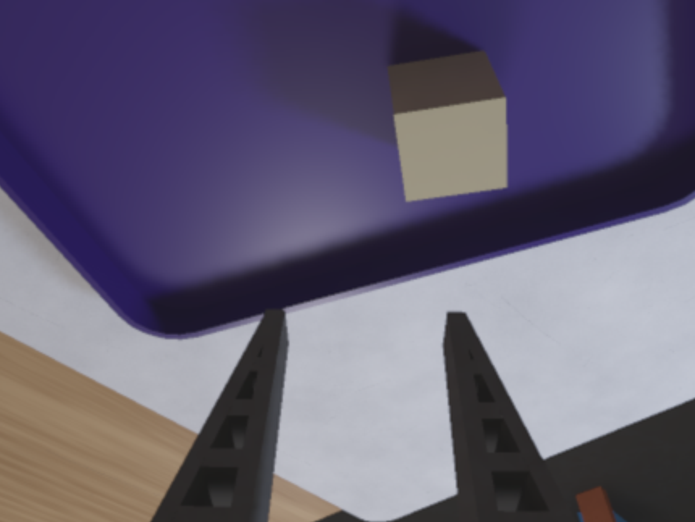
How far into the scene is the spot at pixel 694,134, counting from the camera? About 193 millimeters.
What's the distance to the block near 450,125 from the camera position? About 157 millimeters.
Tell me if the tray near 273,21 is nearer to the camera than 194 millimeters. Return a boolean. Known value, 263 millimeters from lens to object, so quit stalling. False
